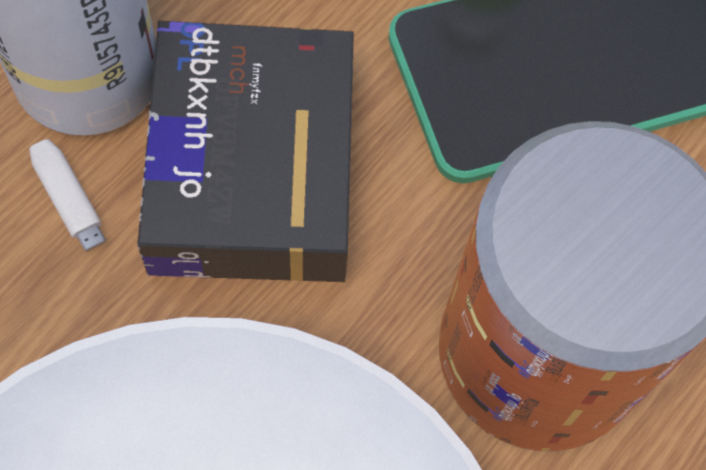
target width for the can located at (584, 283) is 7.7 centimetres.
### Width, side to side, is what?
~7.1 centimetres

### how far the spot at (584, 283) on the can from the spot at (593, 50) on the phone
~17 centimetres

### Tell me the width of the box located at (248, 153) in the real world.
~6.8 centimetres

